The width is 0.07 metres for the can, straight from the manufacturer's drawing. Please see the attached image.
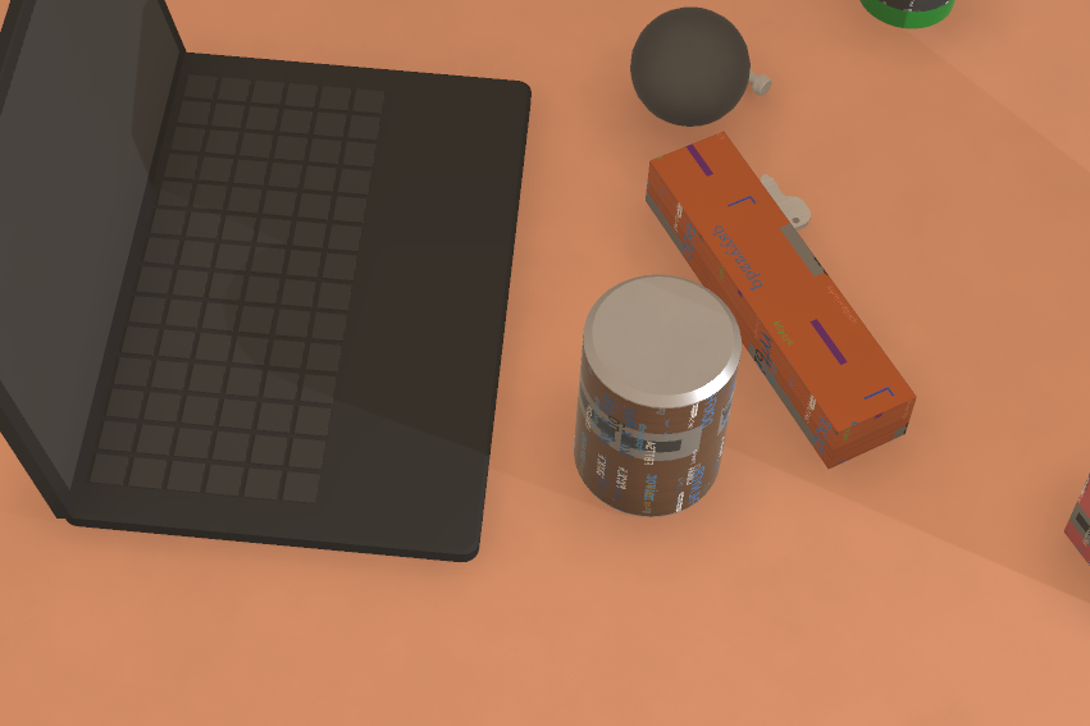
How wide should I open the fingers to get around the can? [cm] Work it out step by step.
Real span ~ 7.0 cm (your figure)
There's nothing to calculate: the width is 7.0 cm.
